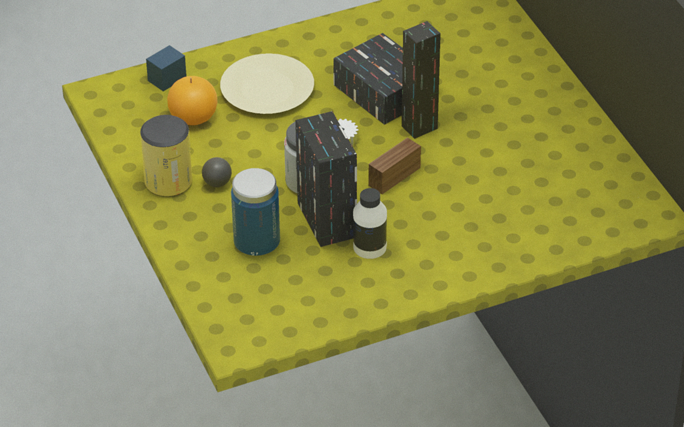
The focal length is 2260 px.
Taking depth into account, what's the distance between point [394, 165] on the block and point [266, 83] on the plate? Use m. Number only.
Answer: 0.32
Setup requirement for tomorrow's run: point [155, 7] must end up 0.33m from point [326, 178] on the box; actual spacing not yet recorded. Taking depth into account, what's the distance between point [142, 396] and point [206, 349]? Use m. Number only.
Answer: 1.11
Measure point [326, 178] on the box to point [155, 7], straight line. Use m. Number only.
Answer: 1.99
